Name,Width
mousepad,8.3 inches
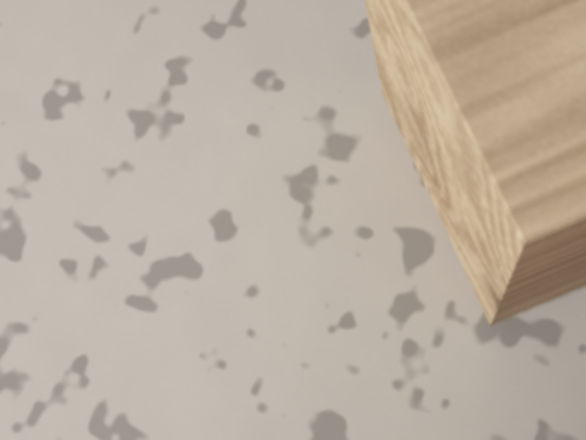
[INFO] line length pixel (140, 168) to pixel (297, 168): 1.4 inches
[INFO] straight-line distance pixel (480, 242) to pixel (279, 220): 2.5 inches
